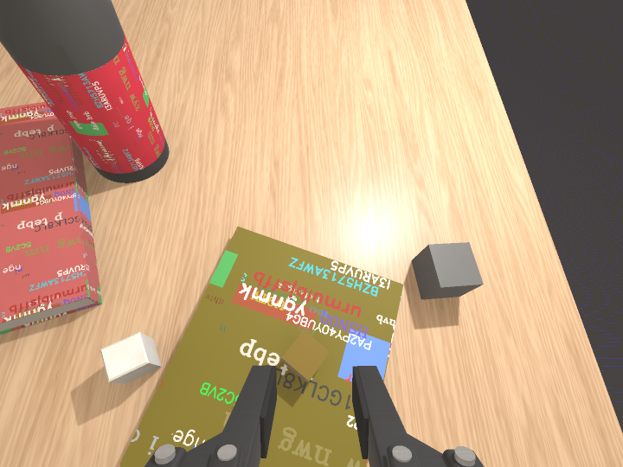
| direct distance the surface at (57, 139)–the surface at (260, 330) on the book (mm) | 245 |
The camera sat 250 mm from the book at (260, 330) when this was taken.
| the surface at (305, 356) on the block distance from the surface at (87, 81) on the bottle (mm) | 229 |
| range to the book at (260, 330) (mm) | 250 |
